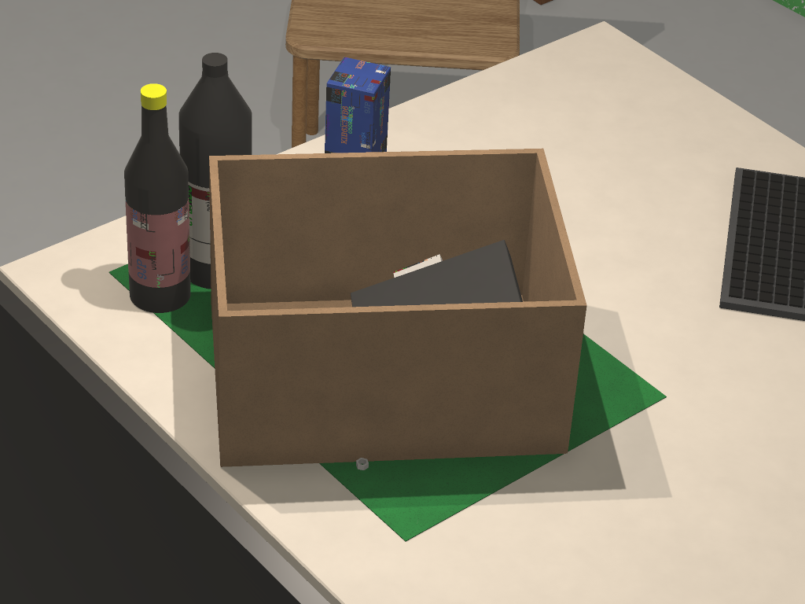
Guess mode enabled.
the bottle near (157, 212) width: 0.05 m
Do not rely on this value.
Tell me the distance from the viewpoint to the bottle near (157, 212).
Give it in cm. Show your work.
Real span ≈ 7.5 cm
Edge pixels: (125, 198), (188, 197)
Span in the image = sqrt((188 - 125)^2 + (198 - 197)^2) = 63 px
Focal length ≈ 2100 px
Depth = focal length * real span / span in the image = 2100 * 7.5 / 63 = 250.0 cm
